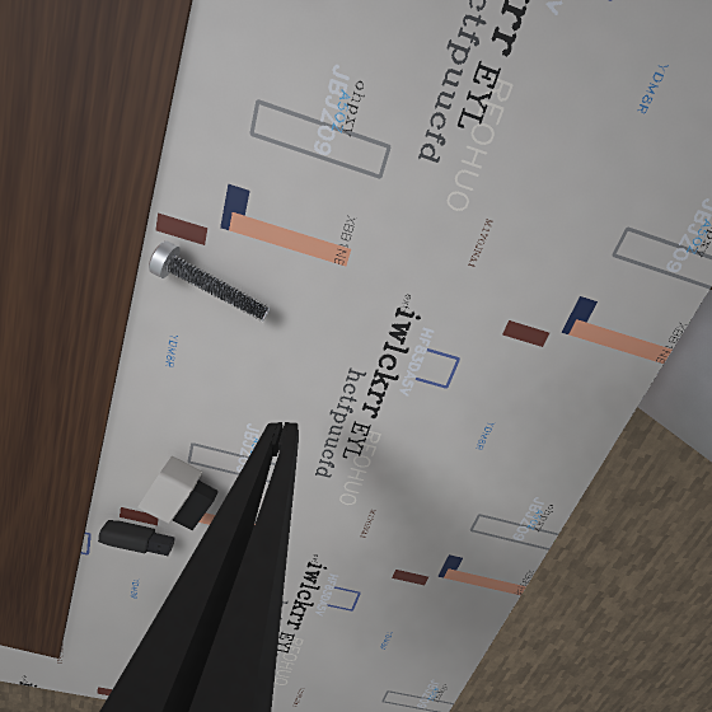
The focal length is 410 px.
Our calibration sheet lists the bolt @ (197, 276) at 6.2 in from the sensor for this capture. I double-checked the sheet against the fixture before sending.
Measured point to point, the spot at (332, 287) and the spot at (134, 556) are 7.1 in apart.
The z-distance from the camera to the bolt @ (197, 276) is 6.2 in.
